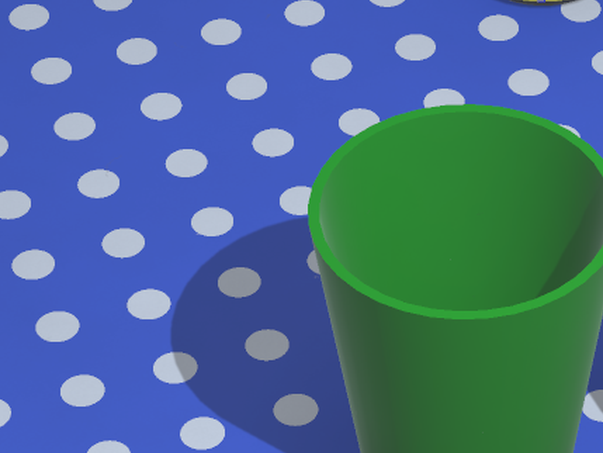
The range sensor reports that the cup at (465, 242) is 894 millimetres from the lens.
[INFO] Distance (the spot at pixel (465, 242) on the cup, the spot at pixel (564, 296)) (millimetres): 68
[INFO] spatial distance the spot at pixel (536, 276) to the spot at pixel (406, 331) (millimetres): 68
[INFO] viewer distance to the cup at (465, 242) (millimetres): 894
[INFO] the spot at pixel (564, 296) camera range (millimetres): 829
